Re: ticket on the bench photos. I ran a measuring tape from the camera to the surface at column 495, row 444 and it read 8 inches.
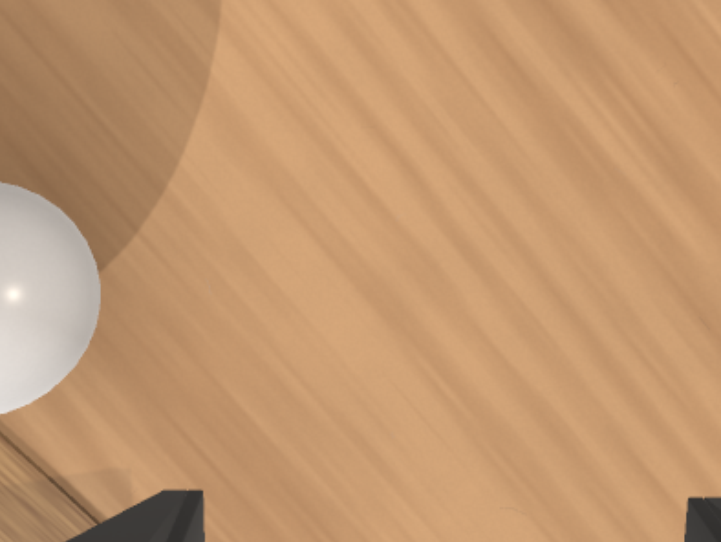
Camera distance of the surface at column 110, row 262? Around 7.8 inches.
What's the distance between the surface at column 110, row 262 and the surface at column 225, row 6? Around 2.4 inches.
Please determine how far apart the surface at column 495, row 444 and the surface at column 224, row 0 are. Around 4.5 inches.
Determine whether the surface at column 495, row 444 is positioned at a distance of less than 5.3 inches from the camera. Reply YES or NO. NO.
